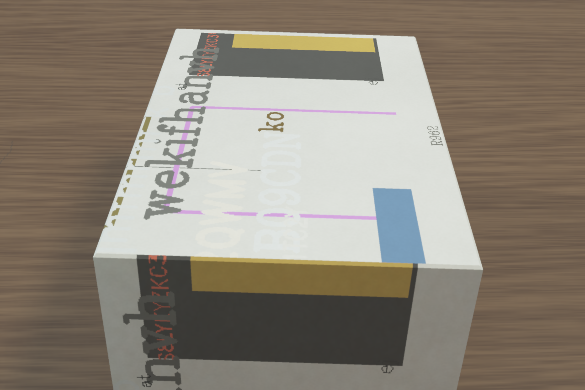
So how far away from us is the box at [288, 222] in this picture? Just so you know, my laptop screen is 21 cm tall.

It's about 21.5 cm away.

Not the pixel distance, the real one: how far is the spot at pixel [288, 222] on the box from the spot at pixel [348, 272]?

Approximately 2.4 cm.

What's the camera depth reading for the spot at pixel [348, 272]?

Roughly 20.3 cm.

